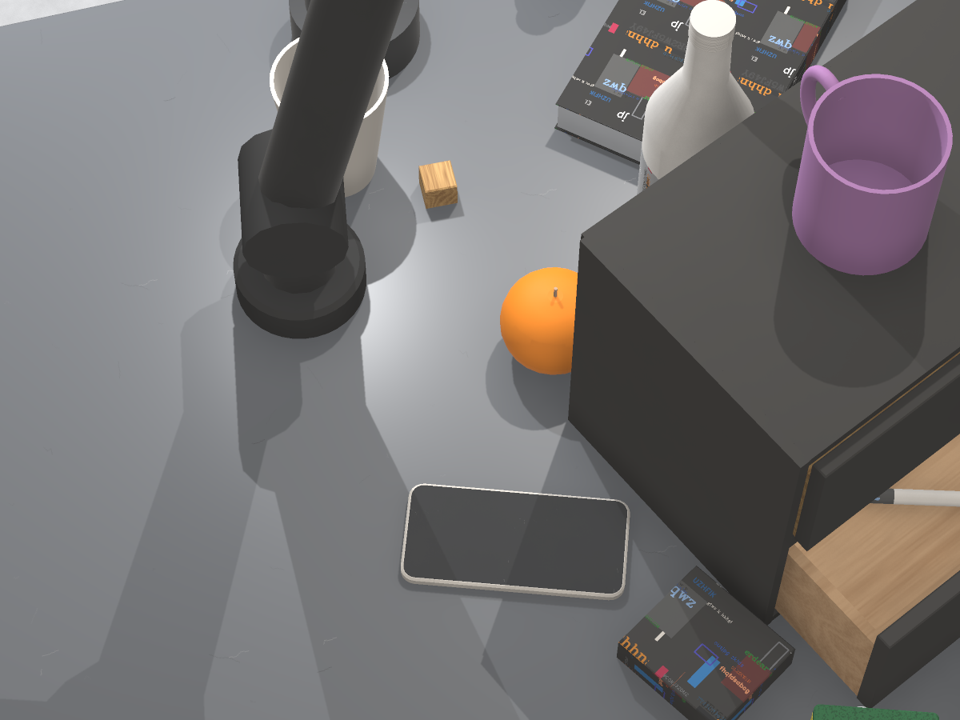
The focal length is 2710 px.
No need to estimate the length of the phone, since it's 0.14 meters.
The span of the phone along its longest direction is 0.14 meters.
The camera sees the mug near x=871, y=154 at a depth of 1.58 meters.
